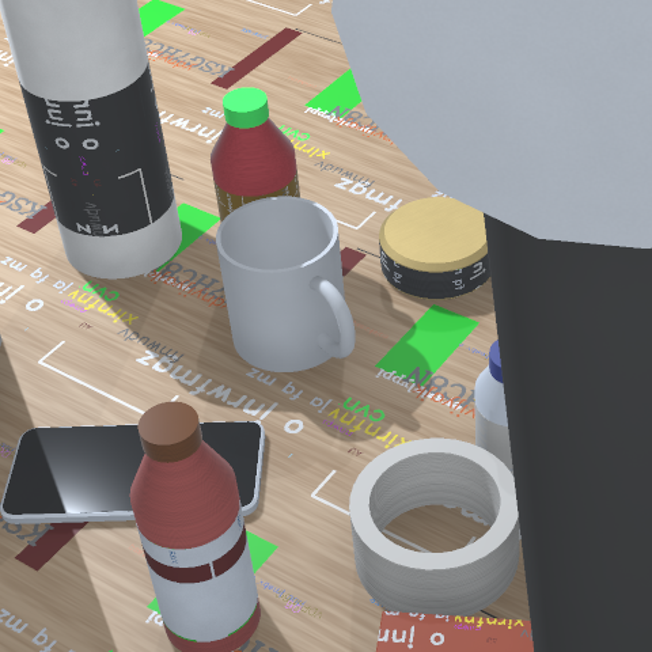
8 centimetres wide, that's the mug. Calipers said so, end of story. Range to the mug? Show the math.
Real size ≈ 8.0 cm (given)
Endpoints: (226, 294), (341, 274)
Apparent size = √((341 − 226)² + (294 − 274)²) = 117 px
Focal length ≈ 1390 px
Depth = focal length × real size ÷ apparent size = 1390 × 8.0 ÷ 117 = 95.0 cm
